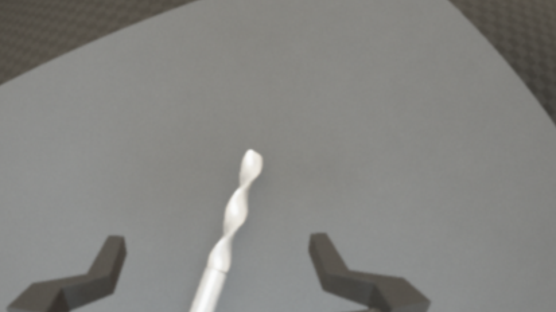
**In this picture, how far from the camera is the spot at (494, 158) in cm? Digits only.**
18.5

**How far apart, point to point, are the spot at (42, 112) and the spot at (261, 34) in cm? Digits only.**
16.6

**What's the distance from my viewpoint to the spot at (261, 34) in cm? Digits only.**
23.4

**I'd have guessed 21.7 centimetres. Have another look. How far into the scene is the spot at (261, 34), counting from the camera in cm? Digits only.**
23.4

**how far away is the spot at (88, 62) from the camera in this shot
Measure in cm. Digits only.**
23.3

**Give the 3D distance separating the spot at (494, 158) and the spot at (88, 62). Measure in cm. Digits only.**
28

